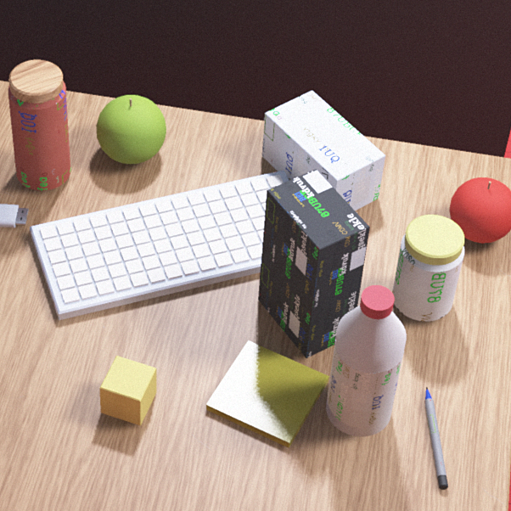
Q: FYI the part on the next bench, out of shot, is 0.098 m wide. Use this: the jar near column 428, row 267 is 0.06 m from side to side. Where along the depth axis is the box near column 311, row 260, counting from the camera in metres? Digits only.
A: 1.35
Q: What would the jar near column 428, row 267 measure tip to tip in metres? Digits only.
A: 0.11
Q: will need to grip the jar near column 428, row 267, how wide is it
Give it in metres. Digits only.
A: 0.06
